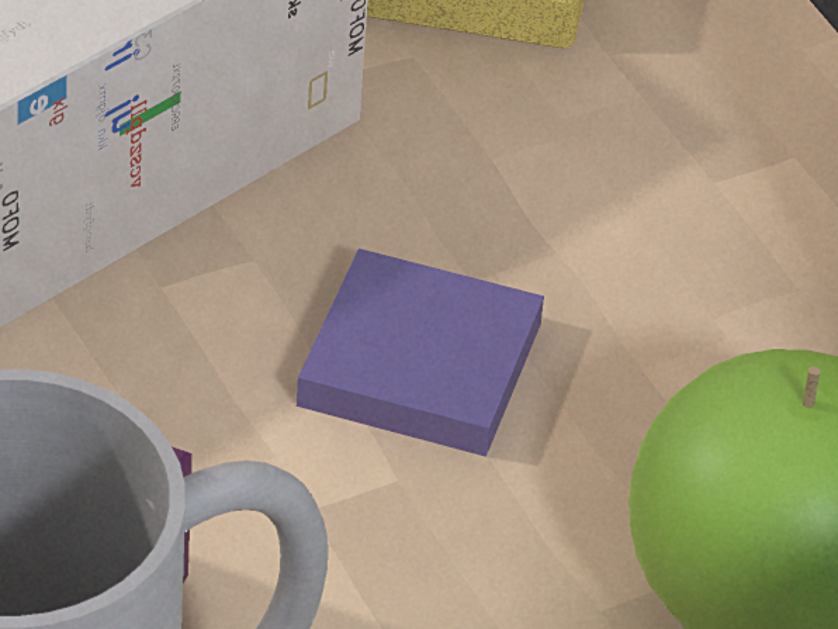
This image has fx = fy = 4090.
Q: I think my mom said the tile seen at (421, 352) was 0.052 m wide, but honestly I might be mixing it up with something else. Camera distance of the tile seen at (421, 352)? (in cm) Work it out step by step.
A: Physical span ≈ 4.8 cm
Opposite edges: (322, 325), (518, 377)
Apparent span = √((518 − 322)² + (377 − 325)²) = 203 px
Distance = focal length × physical span / apparent span = 4090 × 4.8 / 203 = 96.7 cm
